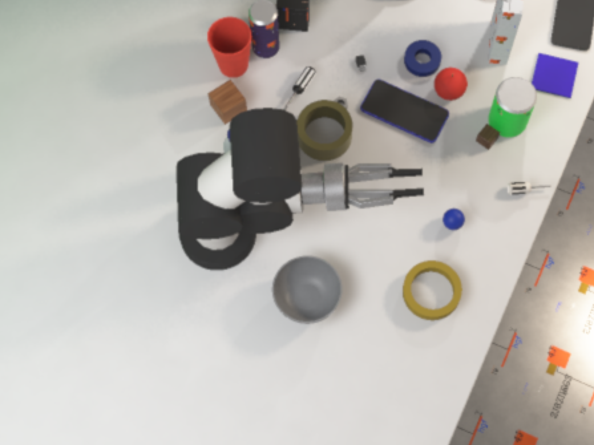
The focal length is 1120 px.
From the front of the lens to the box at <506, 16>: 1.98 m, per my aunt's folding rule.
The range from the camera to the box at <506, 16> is 1.98 m.
